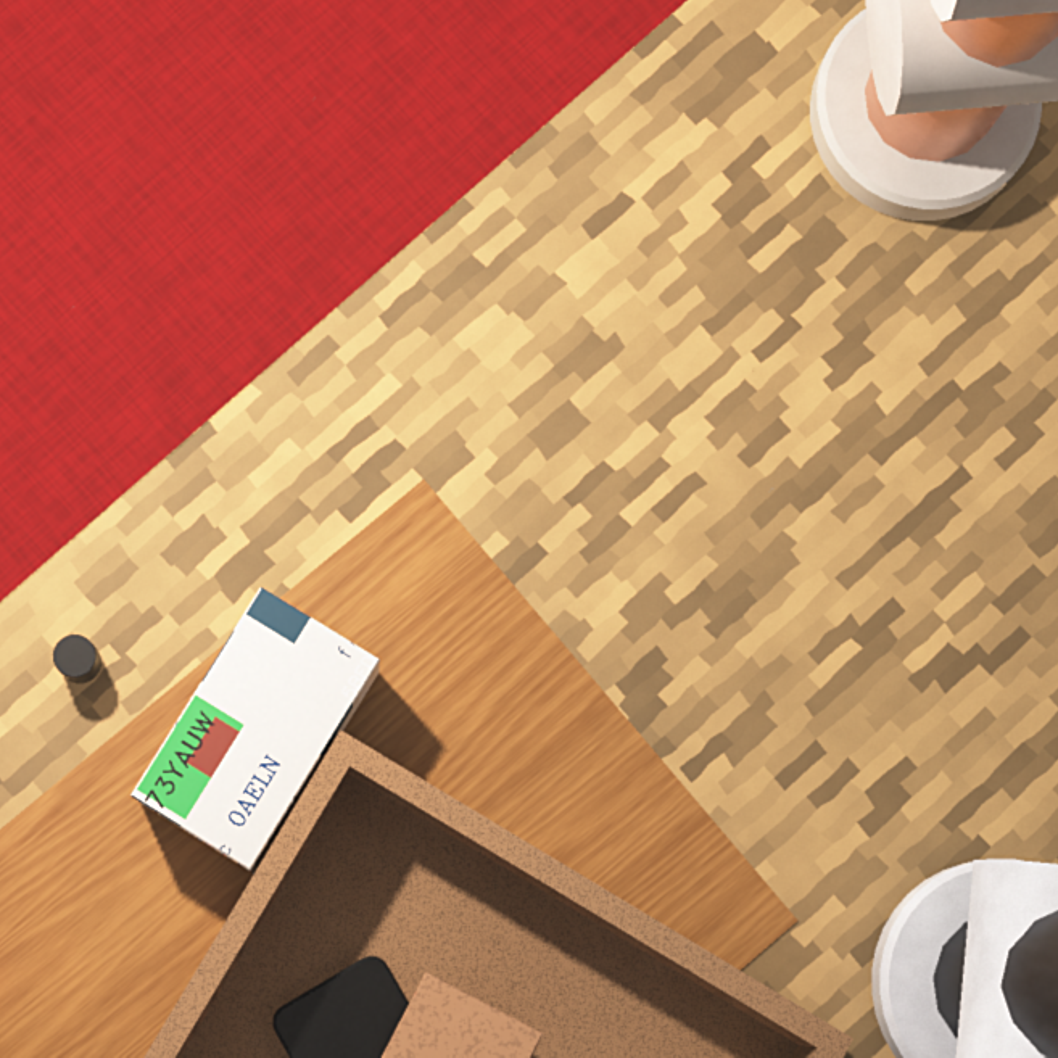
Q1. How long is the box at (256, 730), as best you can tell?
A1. 0.13 meters, roughly.

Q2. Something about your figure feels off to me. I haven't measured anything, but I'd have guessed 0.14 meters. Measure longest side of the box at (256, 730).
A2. 0.13 meters.

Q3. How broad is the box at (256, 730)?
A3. 0.07 meters or so.

